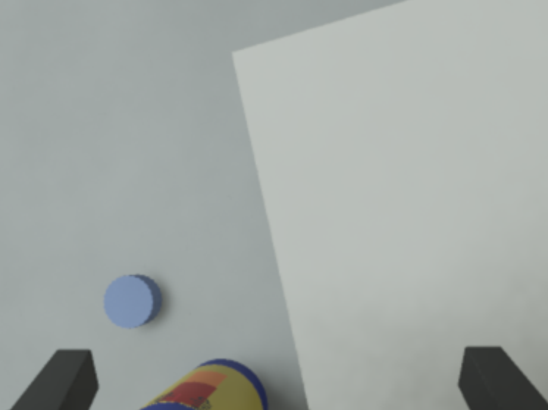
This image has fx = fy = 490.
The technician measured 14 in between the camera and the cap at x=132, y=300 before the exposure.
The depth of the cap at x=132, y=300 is 14 in.
